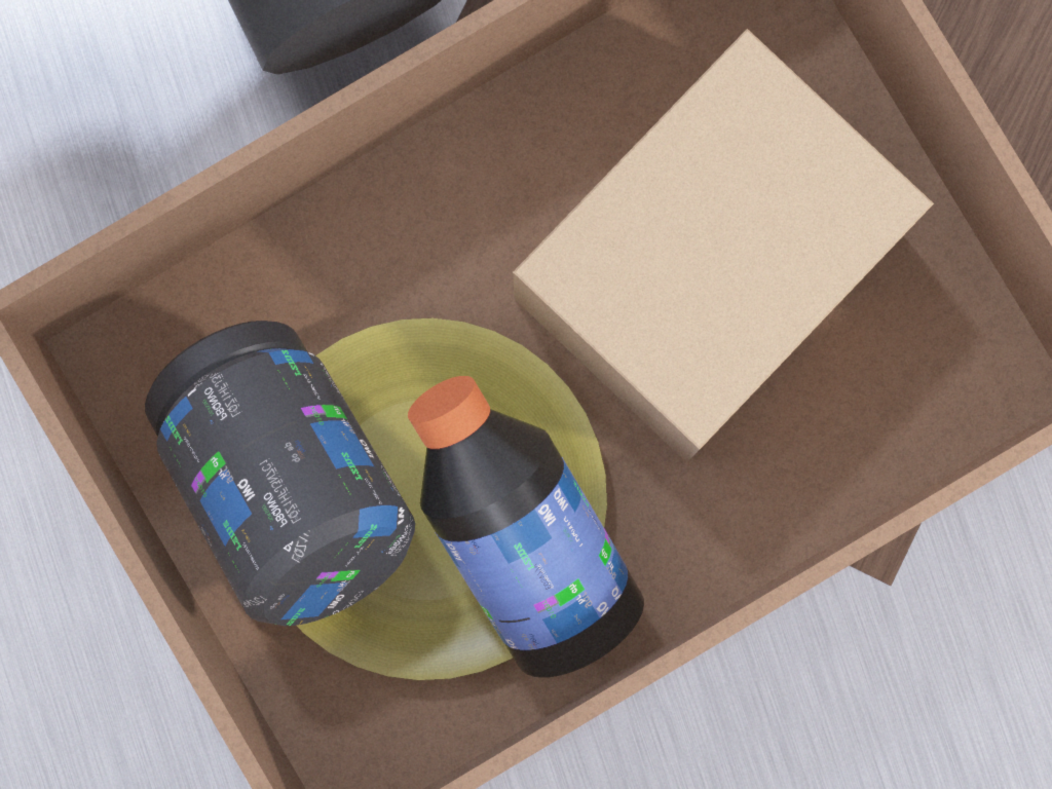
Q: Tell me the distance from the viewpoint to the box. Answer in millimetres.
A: Approx. 1170 mm
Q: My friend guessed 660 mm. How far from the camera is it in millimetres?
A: Approx. 1170 mm
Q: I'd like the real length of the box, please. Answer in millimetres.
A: Approx. 148 mm
